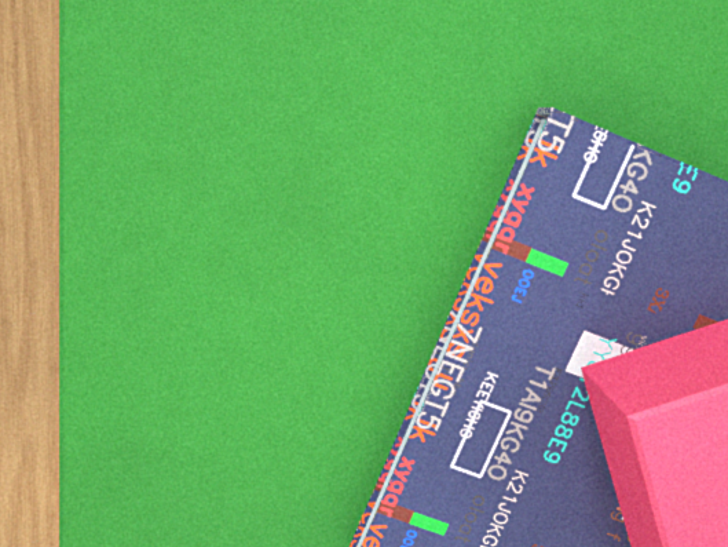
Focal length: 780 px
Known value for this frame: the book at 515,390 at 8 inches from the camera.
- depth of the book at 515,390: 8 inches
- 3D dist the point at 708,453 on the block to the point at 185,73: 6 inches
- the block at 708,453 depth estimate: 6.7 inches
